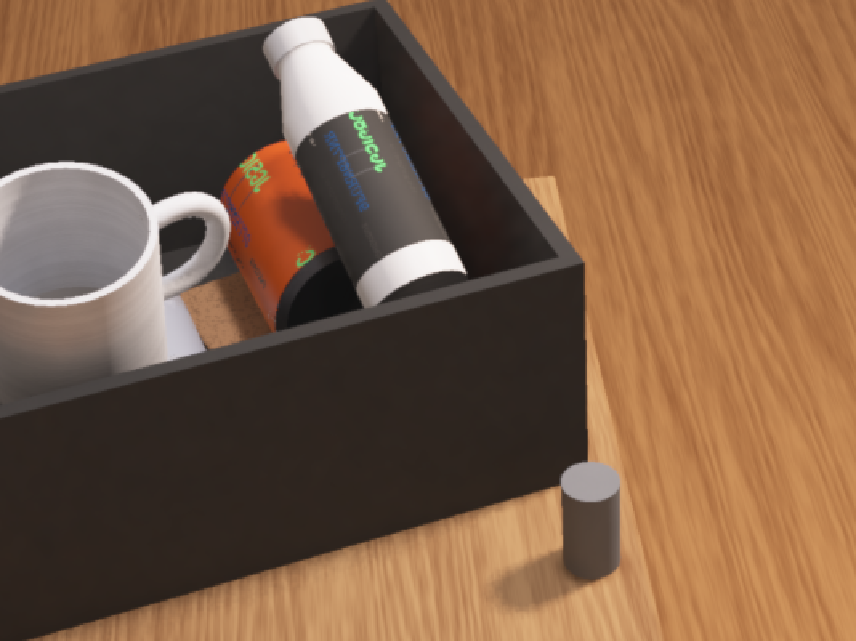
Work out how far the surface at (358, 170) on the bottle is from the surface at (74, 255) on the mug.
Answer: 12.8 cm
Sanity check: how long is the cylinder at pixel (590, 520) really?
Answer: 5 cm
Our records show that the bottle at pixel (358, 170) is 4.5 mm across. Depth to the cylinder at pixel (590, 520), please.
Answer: 82 cm
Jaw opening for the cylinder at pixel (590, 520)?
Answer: 2.4 cm
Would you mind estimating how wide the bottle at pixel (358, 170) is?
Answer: About 4.5 cm, going by the photo. Is 4.5 mm a typo?
